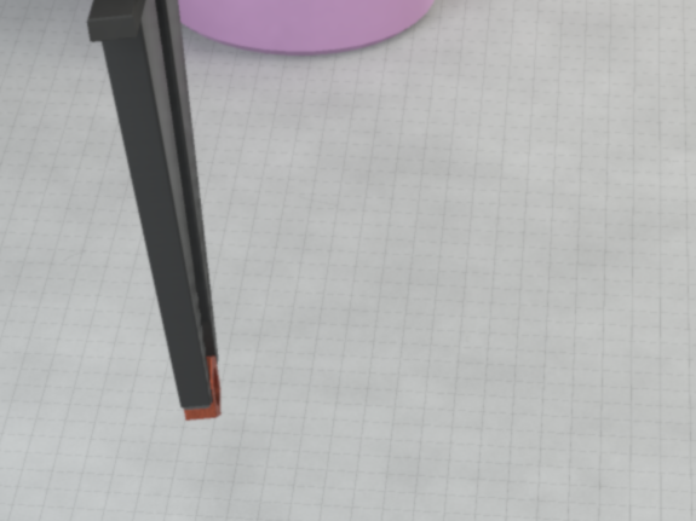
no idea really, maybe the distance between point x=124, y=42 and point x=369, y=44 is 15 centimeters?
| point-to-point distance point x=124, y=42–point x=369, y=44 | 54.6 centimeters. |
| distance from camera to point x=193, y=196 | 89.4 centimeters. |
